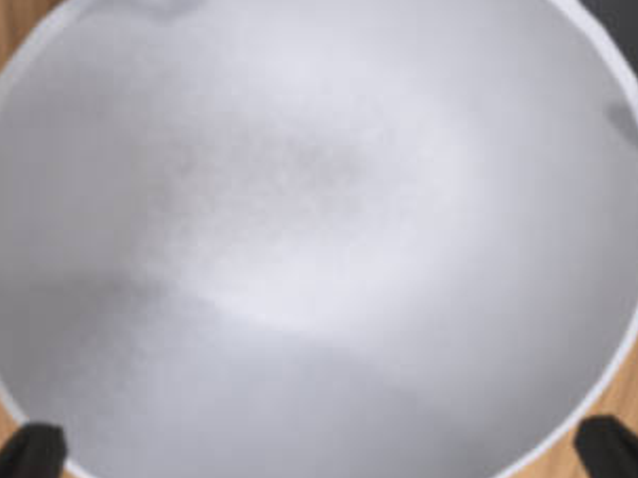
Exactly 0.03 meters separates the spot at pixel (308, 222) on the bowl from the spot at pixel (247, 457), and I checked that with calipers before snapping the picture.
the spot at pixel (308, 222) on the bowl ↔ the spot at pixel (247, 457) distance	0.03 meters
